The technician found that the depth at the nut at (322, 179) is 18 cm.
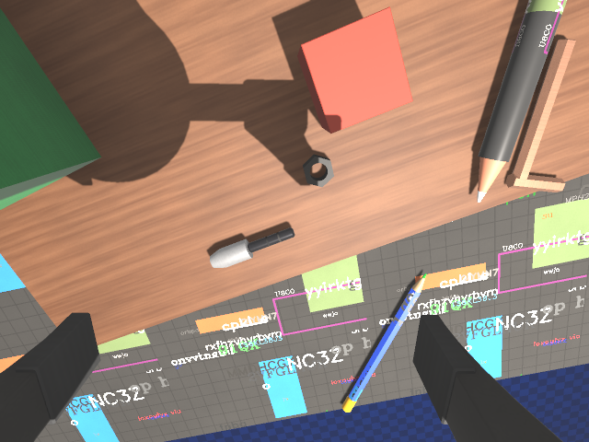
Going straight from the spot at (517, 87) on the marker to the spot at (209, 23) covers 15.2 cm.
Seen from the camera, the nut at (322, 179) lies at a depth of 18 cm.
